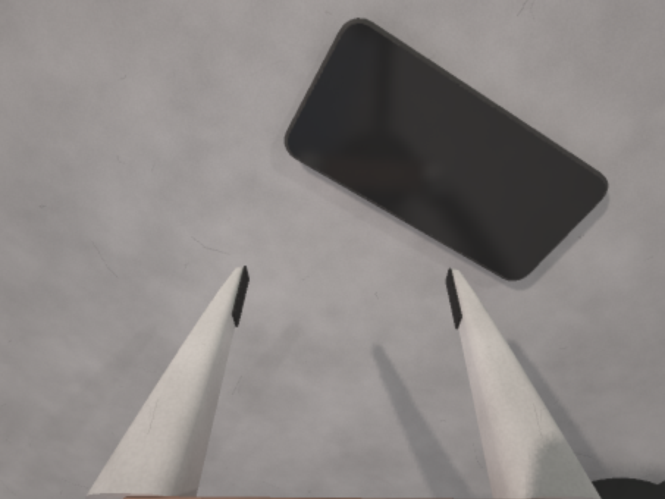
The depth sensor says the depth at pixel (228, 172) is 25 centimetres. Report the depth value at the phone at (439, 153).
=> ~21.8 centimetres
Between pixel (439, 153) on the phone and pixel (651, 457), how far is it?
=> ~31.8 centimetres
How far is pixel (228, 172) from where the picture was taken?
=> 25 centimetres
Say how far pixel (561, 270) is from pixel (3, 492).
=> ~58 centimetres
